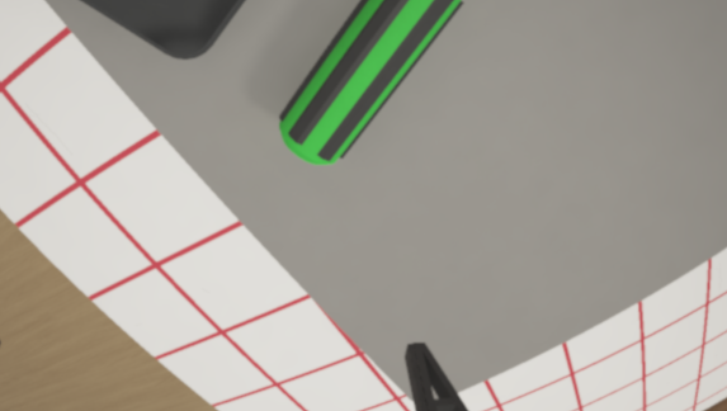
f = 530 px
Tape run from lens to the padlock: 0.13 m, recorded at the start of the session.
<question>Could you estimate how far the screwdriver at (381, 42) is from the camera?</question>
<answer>0.143 m</answer>
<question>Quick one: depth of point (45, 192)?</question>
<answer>0.18 m</answer>
